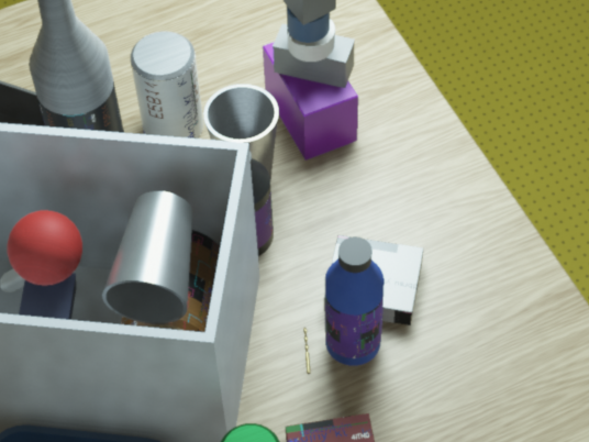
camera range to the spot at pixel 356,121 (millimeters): 1433
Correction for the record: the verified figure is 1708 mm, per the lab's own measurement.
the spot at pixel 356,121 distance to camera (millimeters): 1708
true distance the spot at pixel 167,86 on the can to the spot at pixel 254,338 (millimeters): 321
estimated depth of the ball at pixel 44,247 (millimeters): 1408
